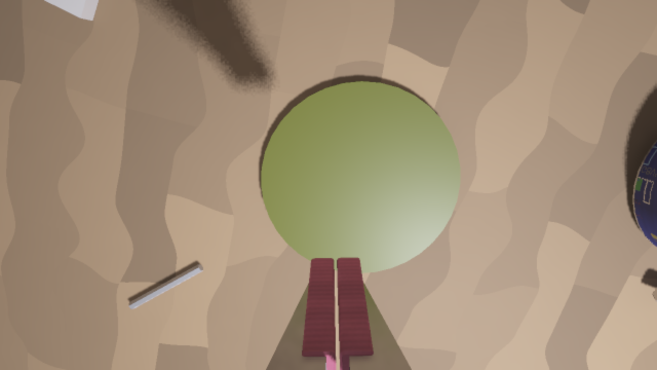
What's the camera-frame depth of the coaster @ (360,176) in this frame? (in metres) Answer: 0.189
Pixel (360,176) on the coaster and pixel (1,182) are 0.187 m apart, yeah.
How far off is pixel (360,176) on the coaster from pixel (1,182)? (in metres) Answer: 0.187
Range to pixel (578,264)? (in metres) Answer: 0.206
